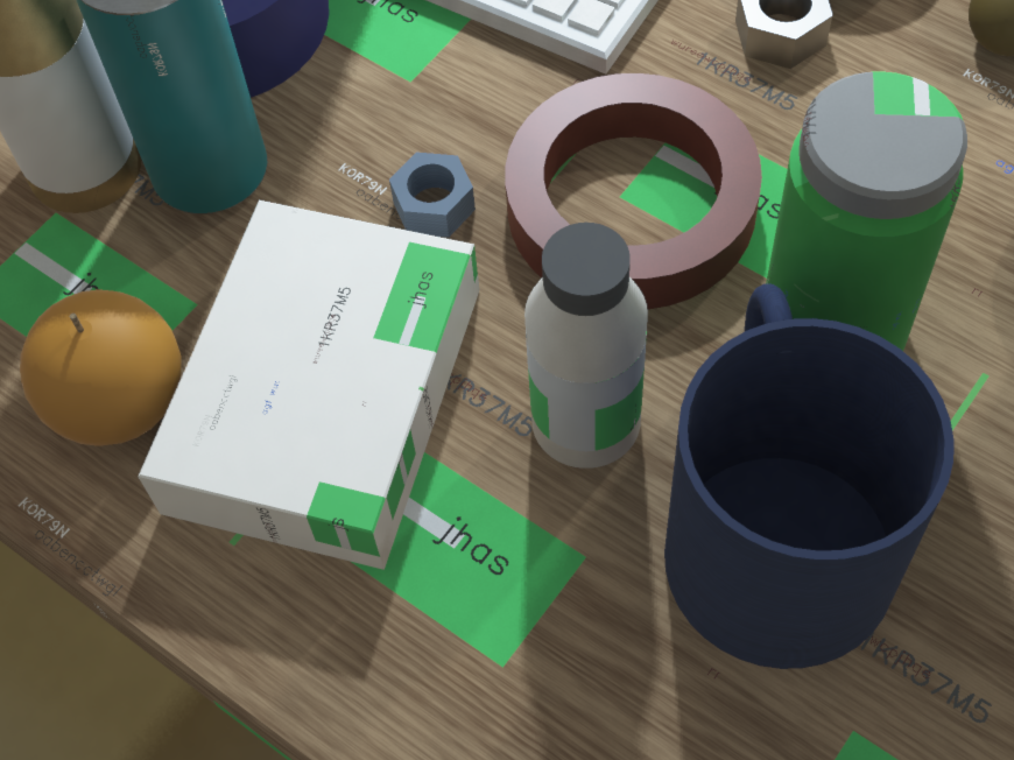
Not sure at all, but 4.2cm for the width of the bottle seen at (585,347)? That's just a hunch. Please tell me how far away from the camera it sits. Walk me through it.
Actual size ≈ 4.2 cm
Endpoints: (527, 345), (645, 345)
Size in pixels = 645 - 527 = 118 px
Focal length ≈ 1510 px
Distance from the camera = focal length * actual size / size in pixels = 1510 * 4.2 / 118 = 53.7 cm
